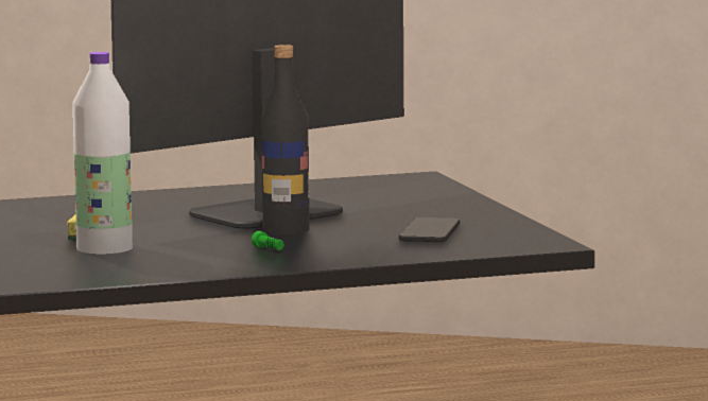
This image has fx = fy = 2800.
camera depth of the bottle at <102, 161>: 435cm
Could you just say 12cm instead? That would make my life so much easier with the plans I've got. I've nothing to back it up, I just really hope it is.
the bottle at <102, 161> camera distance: 435cm
